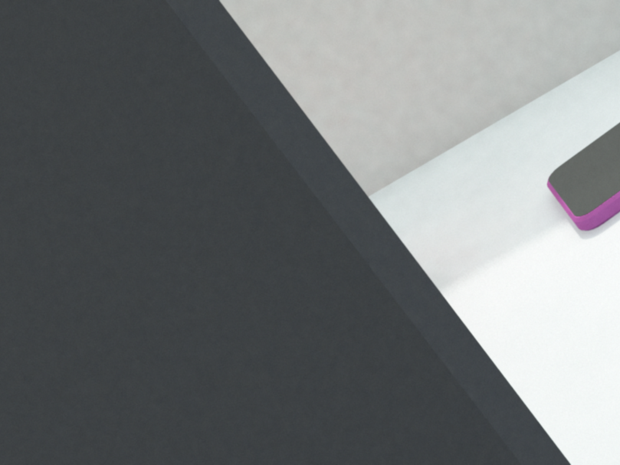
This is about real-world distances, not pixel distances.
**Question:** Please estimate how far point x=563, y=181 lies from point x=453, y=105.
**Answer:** ~154 millimetres.

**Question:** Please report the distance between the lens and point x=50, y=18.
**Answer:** ~635 millimetres.

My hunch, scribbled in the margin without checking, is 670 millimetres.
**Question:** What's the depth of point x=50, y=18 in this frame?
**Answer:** ~635 millimetres.

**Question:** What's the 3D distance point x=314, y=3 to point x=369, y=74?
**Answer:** ~48 millimetres.

